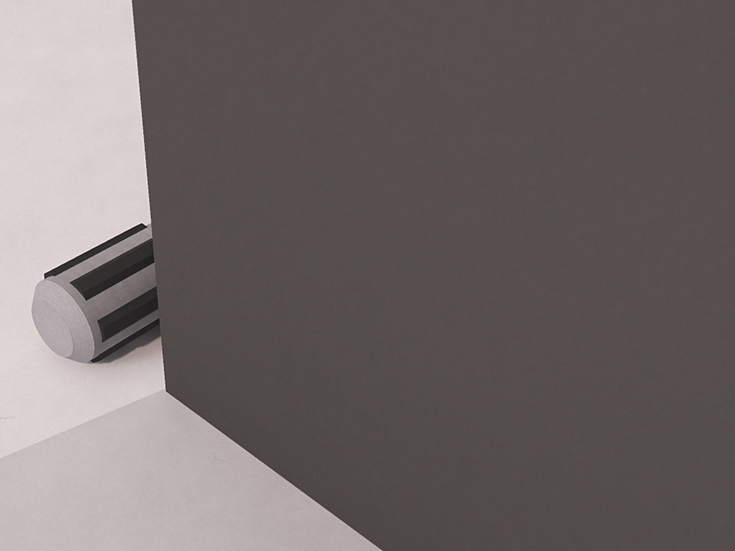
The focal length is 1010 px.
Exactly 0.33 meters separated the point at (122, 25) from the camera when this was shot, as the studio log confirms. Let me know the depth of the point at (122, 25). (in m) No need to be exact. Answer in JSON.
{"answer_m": 0.33}
